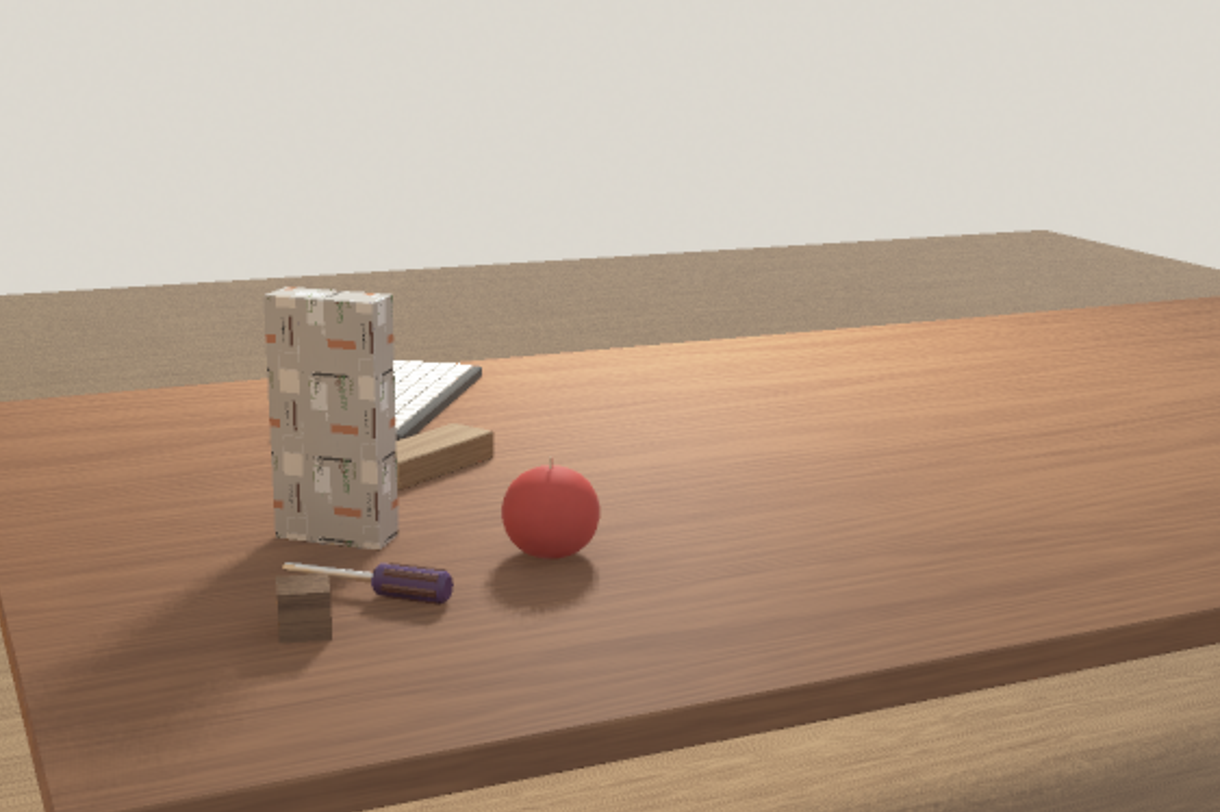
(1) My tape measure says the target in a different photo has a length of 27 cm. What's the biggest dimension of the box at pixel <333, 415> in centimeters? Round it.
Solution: ~21 cm
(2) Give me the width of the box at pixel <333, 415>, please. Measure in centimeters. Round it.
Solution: ~10 cm
